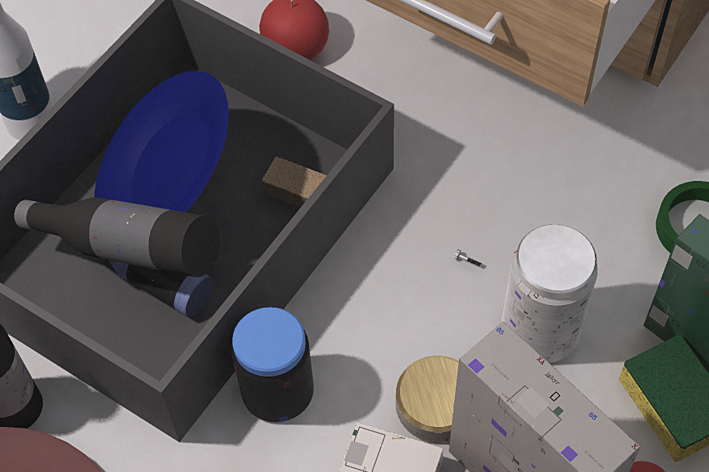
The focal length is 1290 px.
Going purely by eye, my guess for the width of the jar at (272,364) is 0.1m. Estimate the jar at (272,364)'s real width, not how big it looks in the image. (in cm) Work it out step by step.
Depth ≈ 123.3 cm
Endpoints: (236, 373), (310, 355)
Span in pixels = √((310 - 236)² + (373 - 355)²) = 76 px
Actual span = depth · span in pixels / focal length = 123.3 · 76 / 1290 = 7.3 cm
